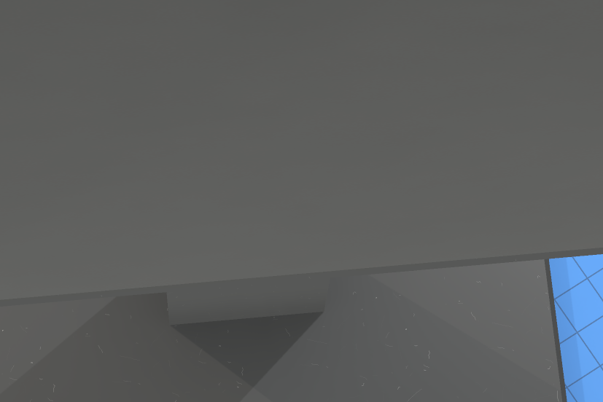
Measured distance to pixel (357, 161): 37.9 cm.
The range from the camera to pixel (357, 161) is 37.9 cm.
